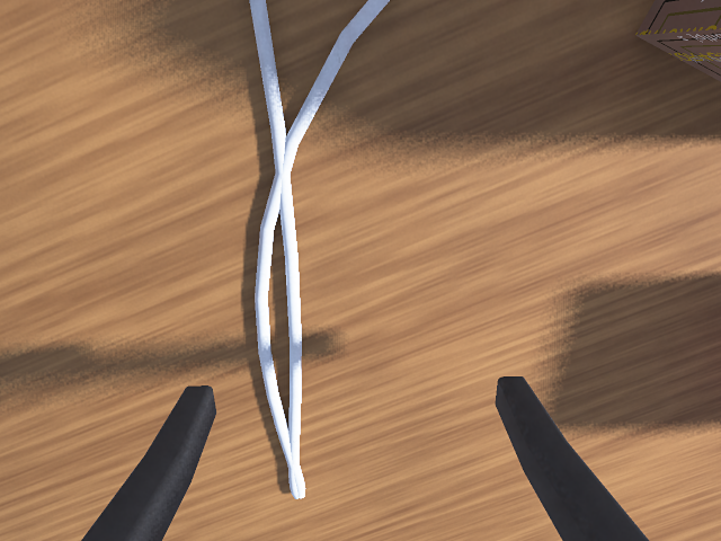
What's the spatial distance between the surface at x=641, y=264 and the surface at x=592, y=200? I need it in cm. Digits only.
2.8
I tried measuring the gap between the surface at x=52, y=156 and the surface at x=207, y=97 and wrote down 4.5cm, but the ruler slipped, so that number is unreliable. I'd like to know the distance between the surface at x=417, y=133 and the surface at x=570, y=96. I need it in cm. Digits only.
4.1
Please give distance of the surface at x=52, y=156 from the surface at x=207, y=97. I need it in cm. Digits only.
4.3
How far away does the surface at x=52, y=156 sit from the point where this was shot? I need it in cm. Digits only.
12.7
